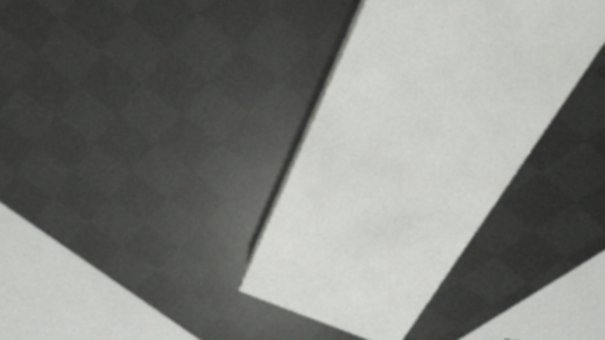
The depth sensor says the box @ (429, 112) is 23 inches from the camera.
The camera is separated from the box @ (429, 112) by 23 inches.
